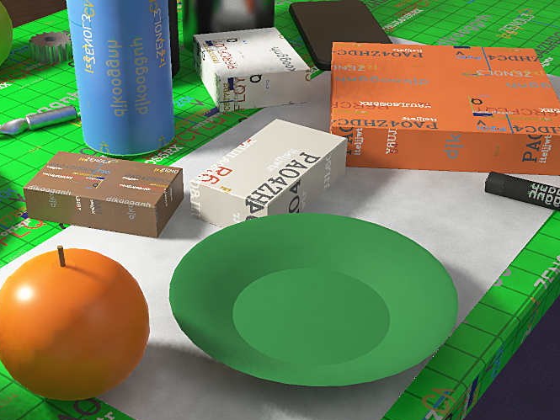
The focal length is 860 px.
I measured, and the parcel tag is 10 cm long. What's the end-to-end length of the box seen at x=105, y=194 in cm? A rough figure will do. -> 9
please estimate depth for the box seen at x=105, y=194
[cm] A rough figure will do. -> 52
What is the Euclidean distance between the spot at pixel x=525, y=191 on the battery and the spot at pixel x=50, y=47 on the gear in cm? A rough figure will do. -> 42
